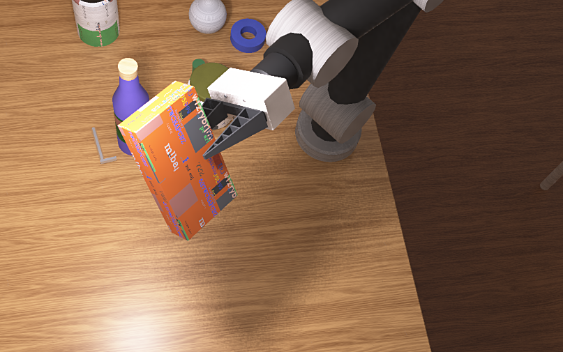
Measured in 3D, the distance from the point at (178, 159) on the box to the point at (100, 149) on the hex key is 45 centimeters.
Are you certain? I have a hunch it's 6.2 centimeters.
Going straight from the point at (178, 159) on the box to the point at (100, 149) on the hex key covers 45 centimeters.
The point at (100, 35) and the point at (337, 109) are 47.4 centimeters apart.
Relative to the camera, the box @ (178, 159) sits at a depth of 91.3 centimeters.
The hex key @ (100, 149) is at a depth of 131.6 centimeters.
